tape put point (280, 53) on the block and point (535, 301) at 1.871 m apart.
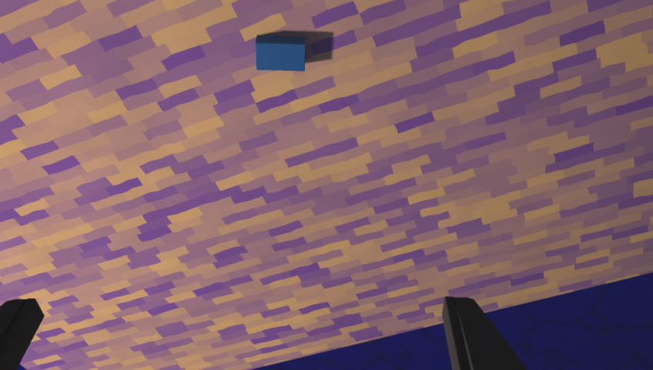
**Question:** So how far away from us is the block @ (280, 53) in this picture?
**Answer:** 0.436 m from the camera.

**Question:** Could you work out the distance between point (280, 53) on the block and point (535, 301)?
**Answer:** It's 1.871 m, as stated.

